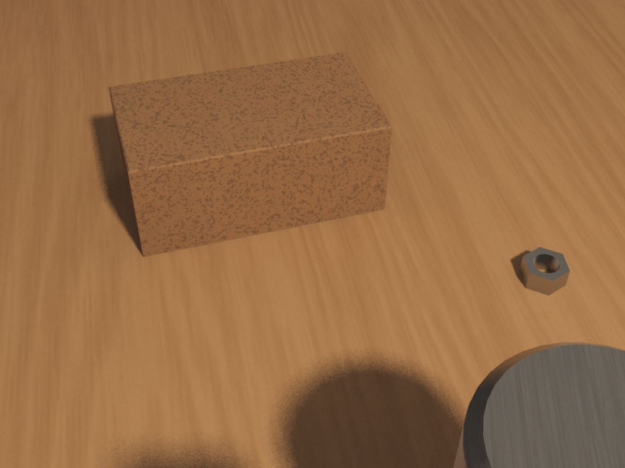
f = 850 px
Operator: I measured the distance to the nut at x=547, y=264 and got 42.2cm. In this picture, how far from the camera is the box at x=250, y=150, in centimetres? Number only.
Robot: 40.3
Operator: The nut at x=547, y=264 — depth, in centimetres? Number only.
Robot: 42.2
